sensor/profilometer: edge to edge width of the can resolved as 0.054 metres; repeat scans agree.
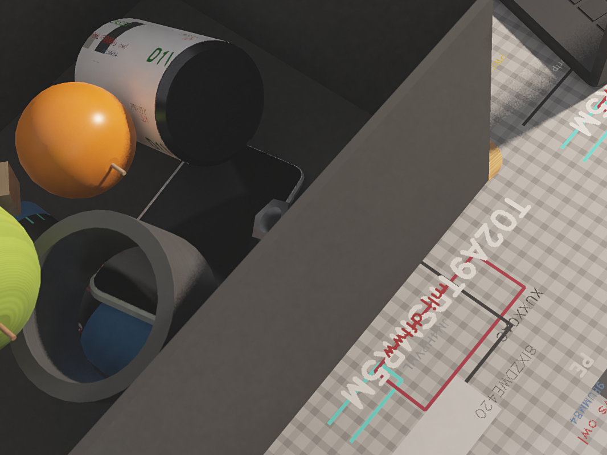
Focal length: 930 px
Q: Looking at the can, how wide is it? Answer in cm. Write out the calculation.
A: Actual size ≈ 5.4 cm (from the question)
Answer: 5.4 cm
